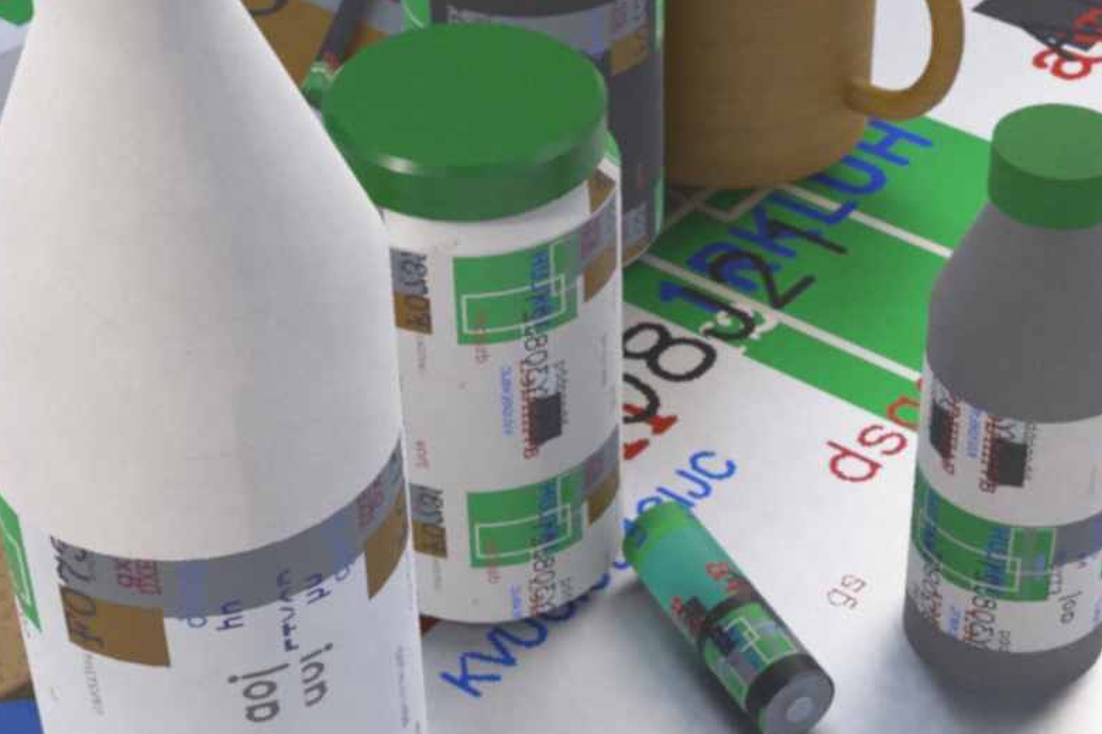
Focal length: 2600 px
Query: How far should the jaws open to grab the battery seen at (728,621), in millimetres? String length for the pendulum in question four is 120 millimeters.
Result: In reality, the battery seen at (728,621) is 20 millimeters wide.
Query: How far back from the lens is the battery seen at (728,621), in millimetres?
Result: The battery seen at (728,621) sits 624 millimeters from the camera.
